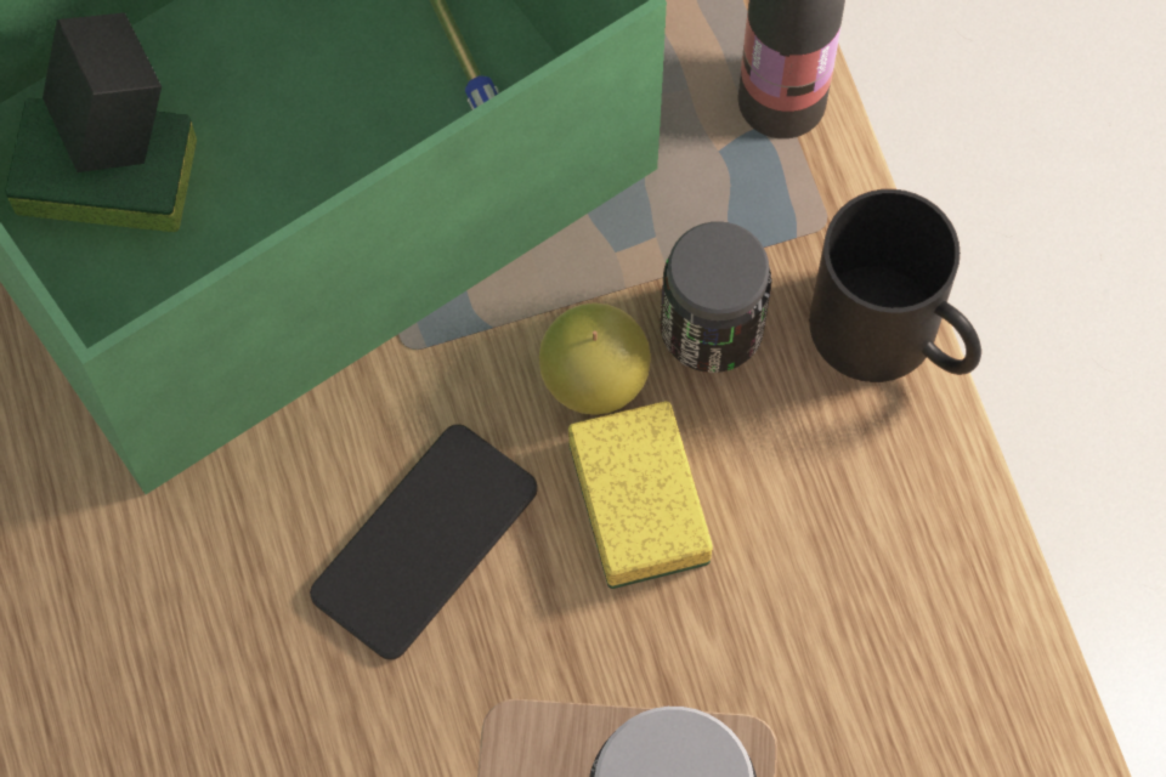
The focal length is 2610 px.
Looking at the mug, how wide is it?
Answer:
0.3 ft
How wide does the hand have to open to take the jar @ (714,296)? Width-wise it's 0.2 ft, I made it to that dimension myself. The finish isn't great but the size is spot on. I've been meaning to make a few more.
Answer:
0.2 ft
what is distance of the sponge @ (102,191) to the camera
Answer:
5.2 ft
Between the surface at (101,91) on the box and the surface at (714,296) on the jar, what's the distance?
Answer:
1.2 ft
